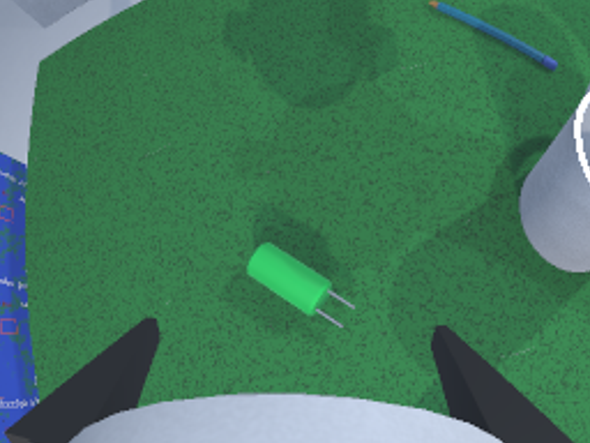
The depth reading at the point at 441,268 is 23.5 cm.
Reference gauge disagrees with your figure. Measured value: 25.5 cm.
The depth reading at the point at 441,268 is 25.5 cm.
